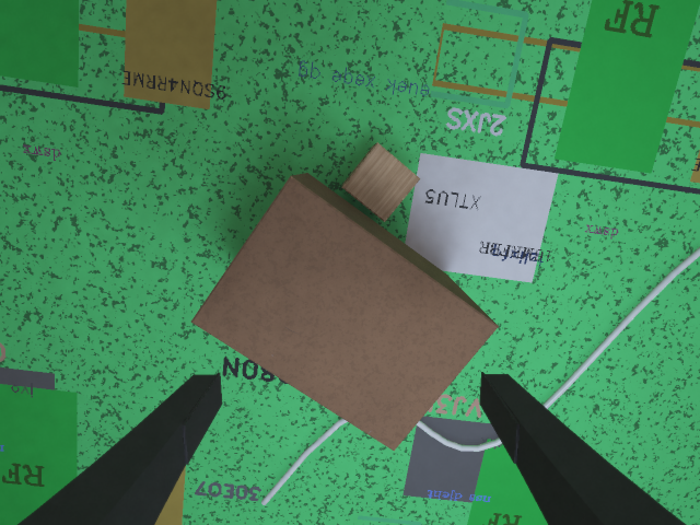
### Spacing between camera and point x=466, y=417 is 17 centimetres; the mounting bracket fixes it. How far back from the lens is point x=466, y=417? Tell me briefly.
Based on your figure, 17 centimetres.

